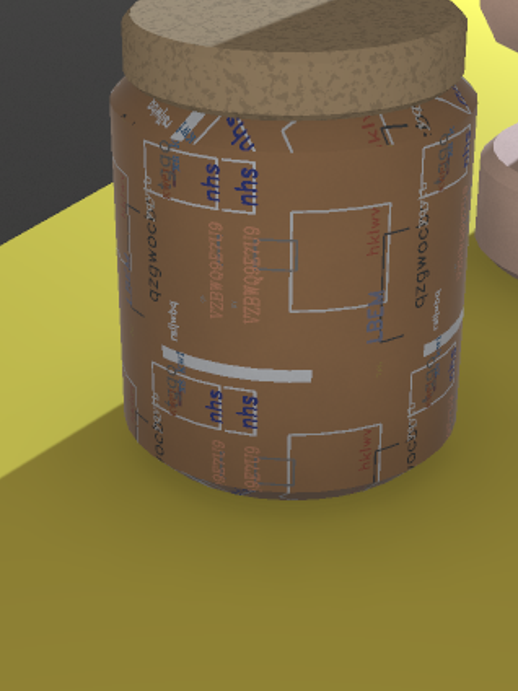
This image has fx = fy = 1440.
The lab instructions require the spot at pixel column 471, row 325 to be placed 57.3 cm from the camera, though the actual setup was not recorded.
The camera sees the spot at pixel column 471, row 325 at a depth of 43.5 cm.
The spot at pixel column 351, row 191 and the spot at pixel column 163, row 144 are 4.2 cm apart.
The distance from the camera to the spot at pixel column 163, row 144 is 31.2 cm.
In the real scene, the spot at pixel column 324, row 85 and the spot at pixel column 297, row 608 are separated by 11.1 cm, point to point.
